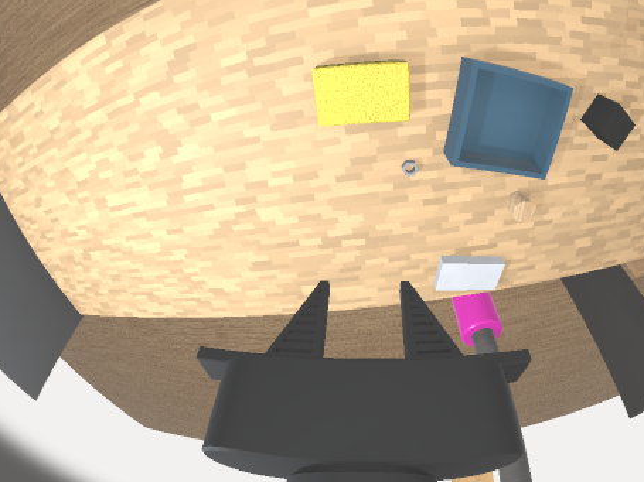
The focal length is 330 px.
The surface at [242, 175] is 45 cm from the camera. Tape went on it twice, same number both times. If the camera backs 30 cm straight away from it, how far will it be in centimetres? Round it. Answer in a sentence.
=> It works out to 75 cm.
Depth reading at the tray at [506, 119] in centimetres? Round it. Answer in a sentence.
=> The depth is 35 cm.
